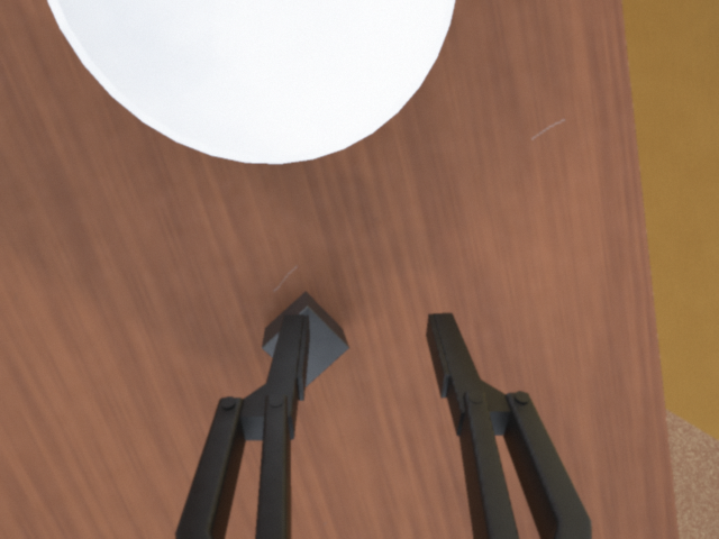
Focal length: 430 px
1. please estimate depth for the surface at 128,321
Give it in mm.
211 mm
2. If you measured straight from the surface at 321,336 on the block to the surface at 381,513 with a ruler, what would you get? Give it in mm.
131 mm
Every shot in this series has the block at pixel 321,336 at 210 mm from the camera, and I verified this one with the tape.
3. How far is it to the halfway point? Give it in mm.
105 mm
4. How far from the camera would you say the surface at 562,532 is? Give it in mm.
112 mm
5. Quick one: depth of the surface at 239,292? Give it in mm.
230 mm
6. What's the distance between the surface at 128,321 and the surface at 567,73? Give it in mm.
269 mm
